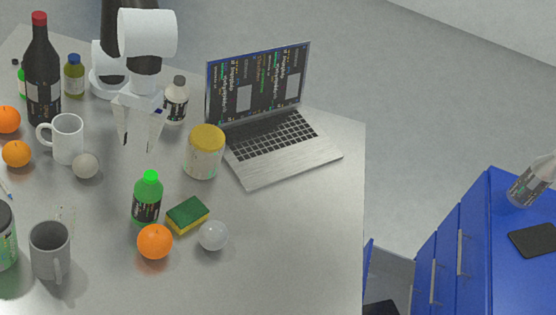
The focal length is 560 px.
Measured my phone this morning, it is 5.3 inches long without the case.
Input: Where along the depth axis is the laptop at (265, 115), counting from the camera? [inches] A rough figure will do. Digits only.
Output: 61
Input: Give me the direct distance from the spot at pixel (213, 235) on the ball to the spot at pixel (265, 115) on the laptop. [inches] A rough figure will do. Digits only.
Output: 19
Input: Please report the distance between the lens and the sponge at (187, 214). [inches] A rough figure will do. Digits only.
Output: 49
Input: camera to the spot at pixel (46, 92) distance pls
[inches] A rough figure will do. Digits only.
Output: 50
